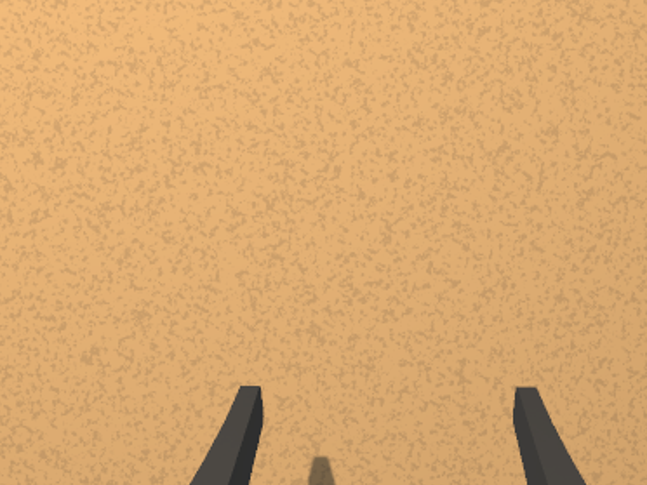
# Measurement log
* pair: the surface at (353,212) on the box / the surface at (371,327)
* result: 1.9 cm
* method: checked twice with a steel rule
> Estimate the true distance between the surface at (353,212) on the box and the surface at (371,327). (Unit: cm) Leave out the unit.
1.9
